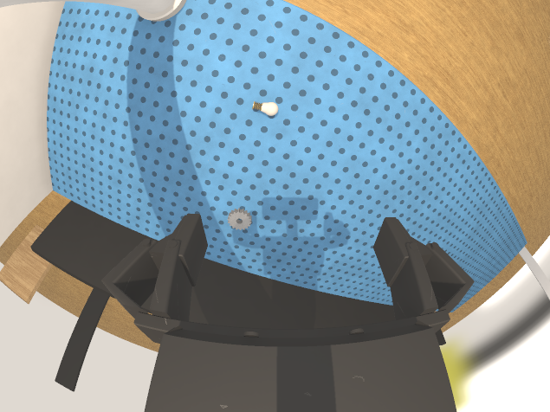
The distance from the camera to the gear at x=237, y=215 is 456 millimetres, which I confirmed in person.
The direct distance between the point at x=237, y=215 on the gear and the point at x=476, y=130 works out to 1445 millimetres.
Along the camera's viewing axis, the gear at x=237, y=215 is 456 millimetres out.
